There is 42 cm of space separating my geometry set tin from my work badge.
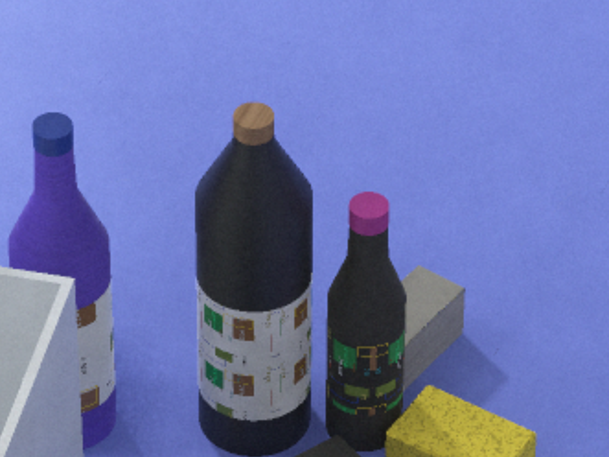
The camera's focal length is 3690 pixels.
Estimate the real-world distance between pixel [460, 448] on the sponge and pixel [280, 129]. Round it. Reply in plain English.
Just about 44 cm.
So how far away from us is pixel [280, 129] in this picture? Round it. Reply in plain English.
316 cm or so.
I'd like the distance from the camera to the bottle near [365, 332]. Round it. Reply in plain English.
Estimated at 279 cm.
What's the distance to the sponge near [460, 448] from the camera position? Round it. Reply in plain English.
283 cm or so.
